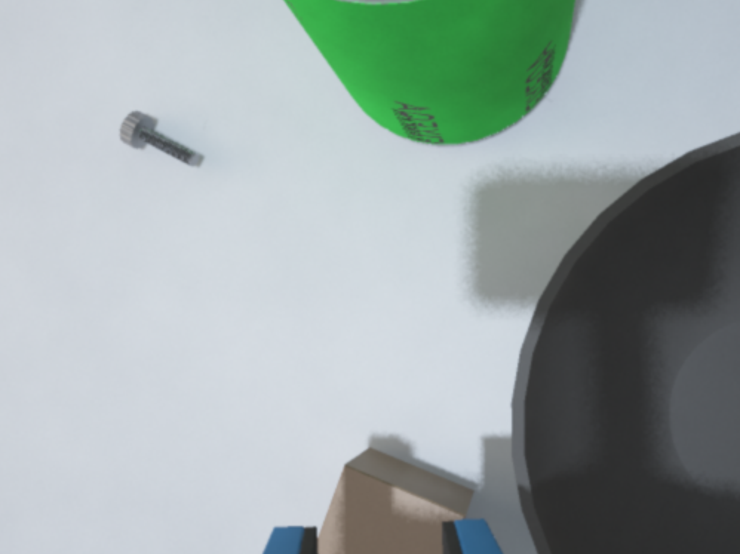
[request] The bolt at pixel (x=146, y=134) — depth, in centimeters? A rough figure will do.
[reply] 25 cm
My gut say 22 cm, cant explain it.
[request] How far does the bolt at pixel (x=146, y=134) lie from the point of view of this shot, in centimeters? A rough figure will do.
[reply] 25 cm
